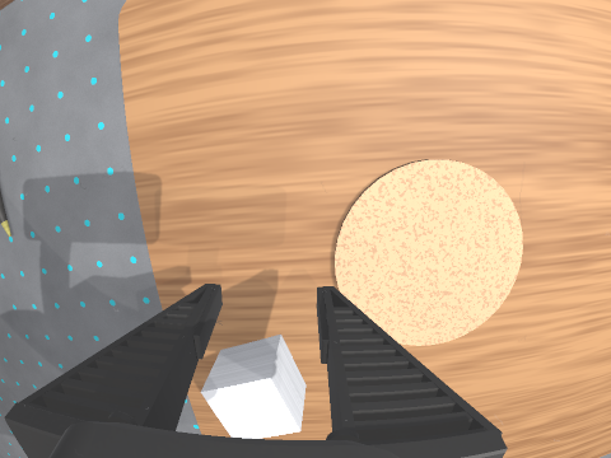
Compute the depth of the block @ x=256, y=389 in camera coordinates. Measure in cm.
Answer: Its depth is about 15.5 cm.
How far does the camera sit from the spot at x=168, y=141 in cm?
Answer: It's roughly 16.3 cm from the lens.
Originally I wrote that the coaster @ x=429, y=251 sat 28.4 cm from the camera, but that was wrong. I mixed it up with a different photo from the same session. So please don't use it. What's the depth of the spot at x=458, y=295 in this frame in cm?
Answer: 17 cm from the camera.
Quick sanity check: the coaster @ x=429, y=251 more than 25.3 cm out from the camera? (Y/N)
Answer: N
